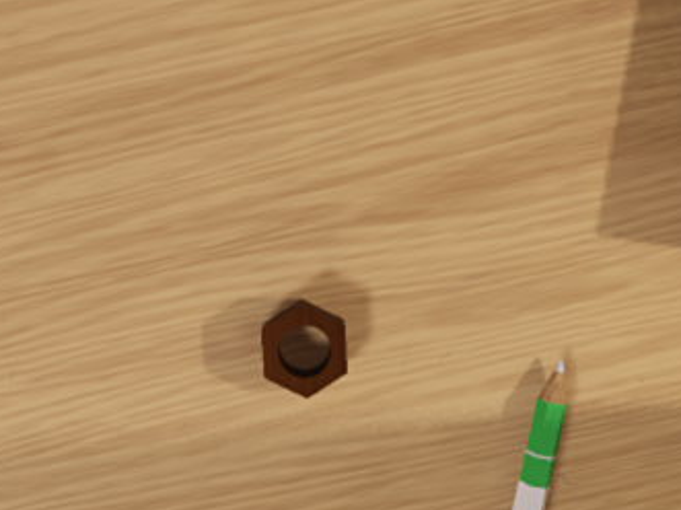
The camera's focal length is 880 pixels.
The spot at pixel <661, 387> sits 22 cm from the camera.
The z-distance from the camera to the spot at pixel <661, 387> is 22 cm.
